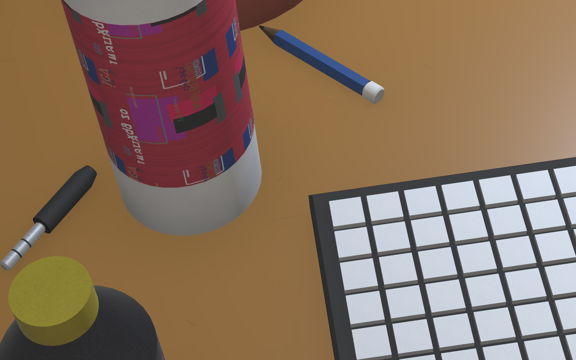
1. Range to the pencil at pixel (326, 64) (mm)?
Relative to the camera, the pencil at pixel (326, 64) sits at a depth of 676mm.
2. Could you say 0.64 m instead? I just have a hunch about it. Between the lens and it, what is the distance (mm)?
The pencil at pixel (326, 64) is at a depth of 676mm.
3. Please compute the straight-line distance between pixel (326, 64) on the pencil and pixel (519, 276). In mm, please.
A string stretched from pixel (326, 64) on the pencil to pixel (519, 276) would measure 176mm.
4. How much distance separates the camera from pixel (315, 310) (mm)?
The distance from the camera to pixel (315, 310) is 588mm.
